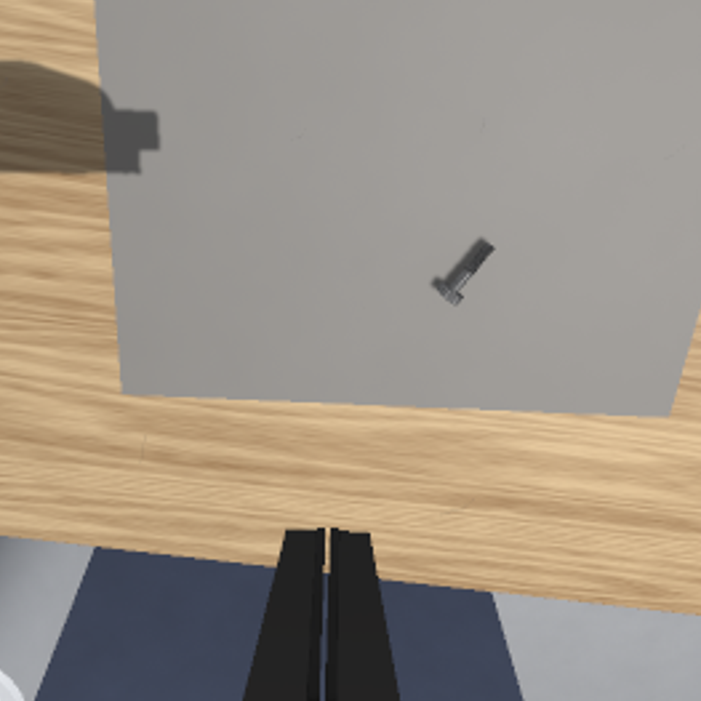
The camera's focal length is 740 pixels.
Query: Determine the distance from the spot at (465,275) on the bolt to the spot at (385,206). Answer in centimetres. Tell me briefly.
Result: The distance is about 4.7 cm.
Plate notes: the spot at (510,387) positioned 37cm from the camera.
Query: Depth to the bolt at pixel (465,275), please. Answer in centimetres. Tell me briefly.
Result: Depth: 33.4 cm.
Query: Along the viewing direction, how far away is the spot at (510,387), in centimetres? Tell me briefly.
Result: The stated value is 37 cm.
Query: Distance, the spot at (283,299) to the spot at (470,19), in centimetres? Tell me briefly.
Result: Straight line: 14.3 cm.
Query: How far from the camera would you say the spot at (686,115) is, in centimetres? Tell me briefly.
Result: 31.5 cm.
